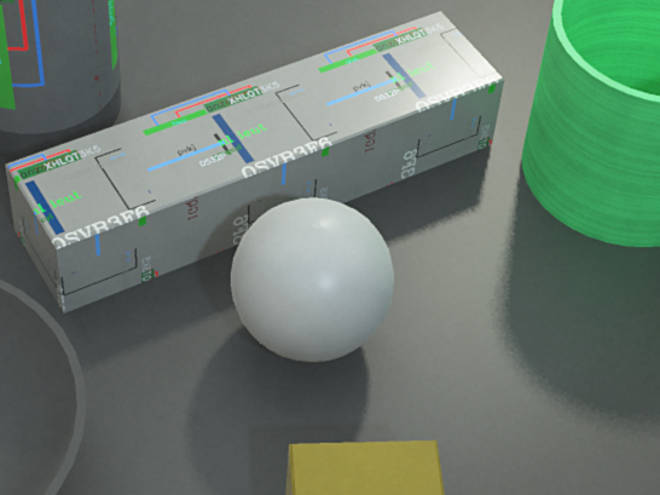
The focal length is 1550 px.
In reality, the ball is 5.5 centimetres wide.
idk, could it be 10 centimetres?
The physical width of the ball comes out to 5.5 centimetres.
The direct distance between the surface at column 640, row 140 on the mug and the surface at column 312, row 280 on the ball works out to 13.4 centimetres.
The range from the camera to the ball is 51 centimetres.
